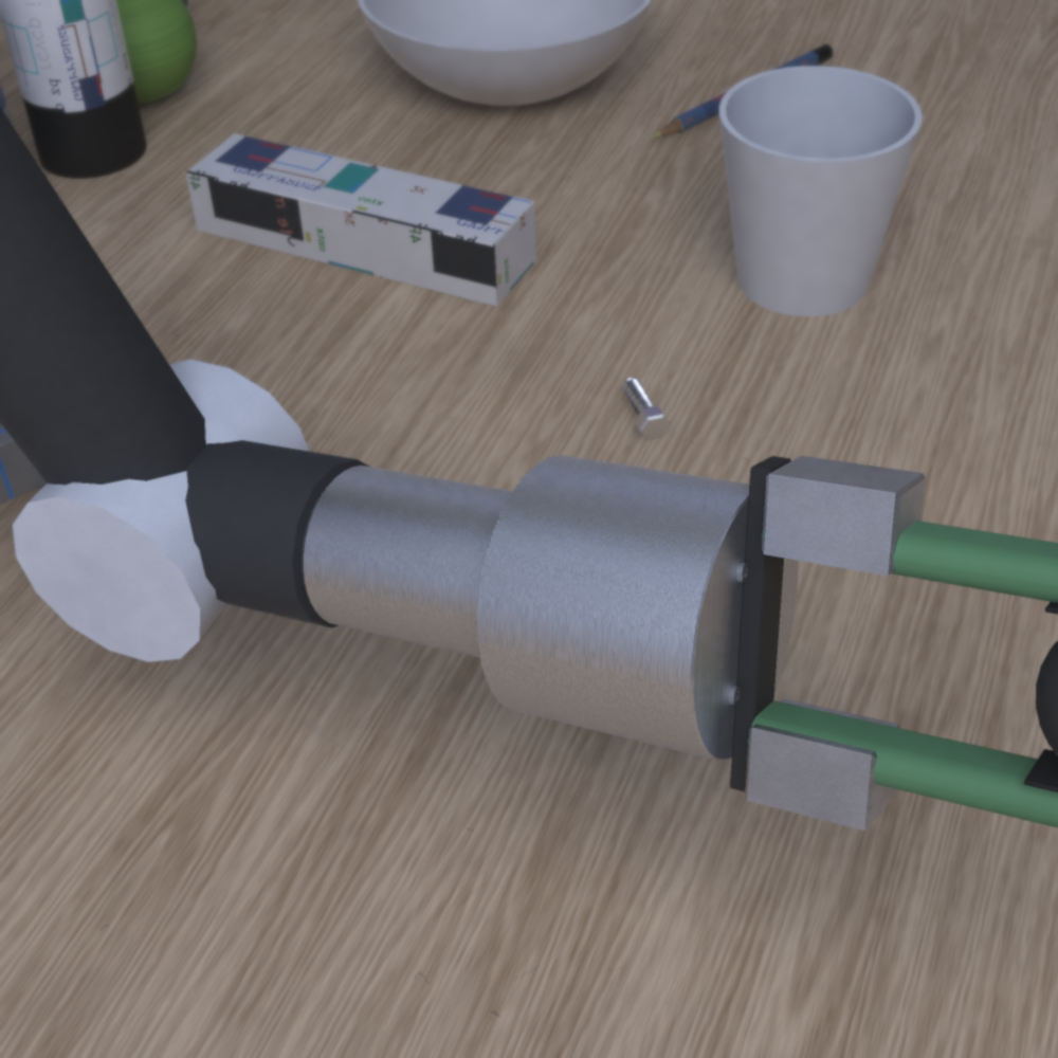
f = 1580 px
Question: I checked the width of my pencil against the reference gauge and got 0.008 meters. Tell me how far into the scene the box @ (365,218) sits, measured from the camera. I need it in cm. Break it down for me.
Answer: Real size ~ 5.4 cm
Edge pixels: (349, 268), (372, 165)
Apparent size = sqrt((372 - 349)**2 + (268 - 165)**2) = 106 px
Depth = focal length * real size / apparent size = 1580 * 5.4 / 106 = 80.5 cm
